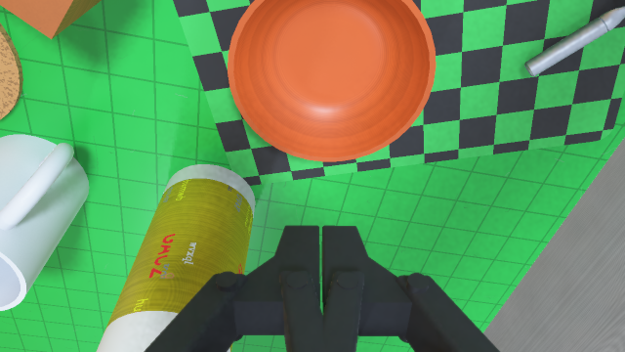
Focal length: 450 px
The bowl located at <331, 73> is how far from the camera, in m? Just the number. 0.249
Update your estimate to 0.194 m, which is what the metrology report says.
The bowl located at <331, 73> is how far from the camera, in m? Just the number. 0.194
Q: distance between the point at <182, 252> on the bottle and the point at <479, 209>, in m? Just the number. 0.158
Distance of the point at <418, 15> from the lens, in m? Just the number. 0.159
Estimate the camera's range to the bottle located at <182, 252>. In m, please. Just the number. 0.18
